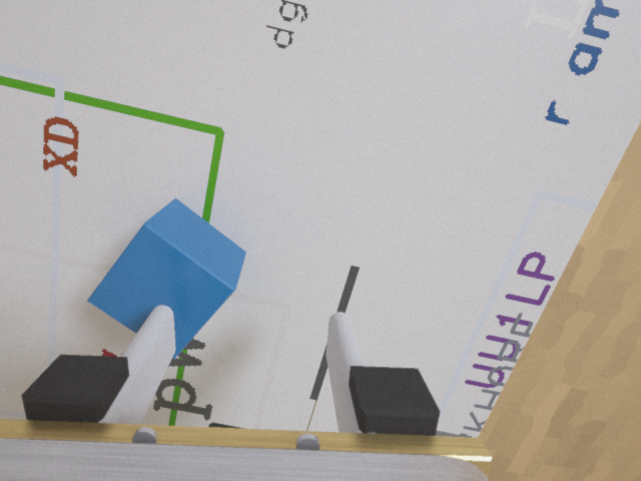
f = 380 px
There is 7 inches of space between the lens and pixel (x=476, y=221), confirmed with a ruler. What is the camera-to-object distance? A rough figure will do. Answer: 7 inches.
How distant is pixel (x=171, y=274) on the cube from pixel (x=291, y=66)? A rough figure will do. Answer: 4 inches.
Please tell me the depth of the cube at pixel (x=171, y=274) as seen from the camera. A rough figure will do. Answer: 5 inches.
